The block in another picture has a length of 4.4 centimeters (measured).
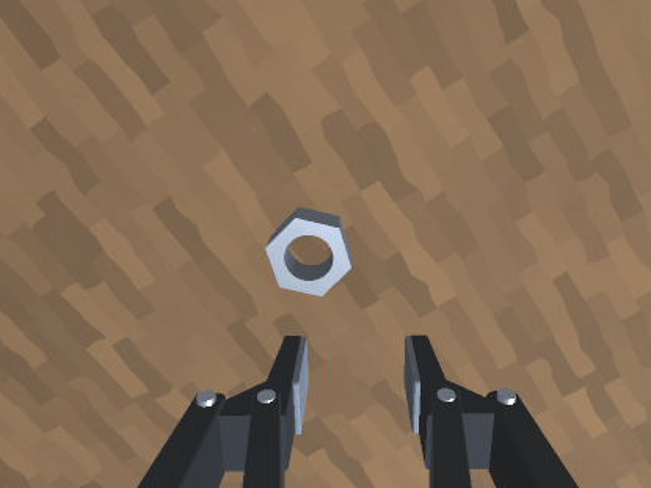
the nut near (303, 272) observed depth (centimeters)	26.1
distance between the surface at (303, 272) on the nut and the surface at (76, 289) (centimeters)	12.8
